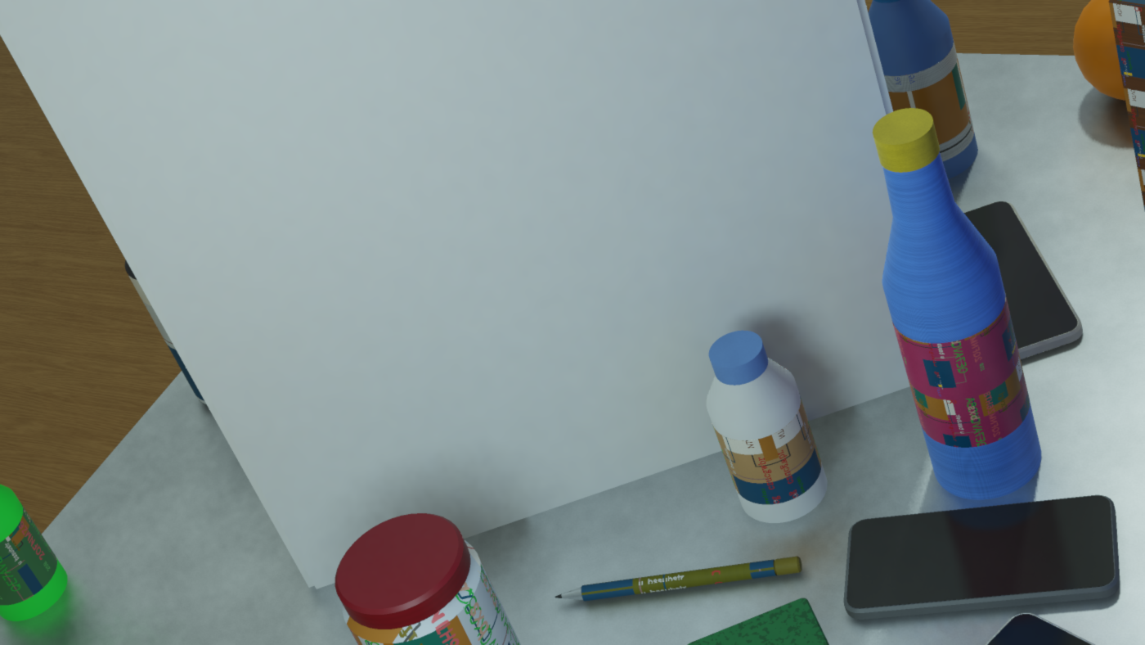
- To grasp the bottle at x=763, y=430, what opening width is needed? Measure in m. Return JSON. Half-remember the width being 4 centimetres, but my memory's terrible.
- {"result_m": 0.05}
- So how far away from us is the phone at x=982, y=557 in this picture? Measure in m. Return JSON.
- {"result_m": 1.071}
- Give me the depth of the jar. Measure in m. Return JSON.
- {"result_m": 1.009}
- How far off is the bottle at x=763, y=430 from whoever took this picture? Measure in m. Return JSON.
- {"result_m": 1.106}
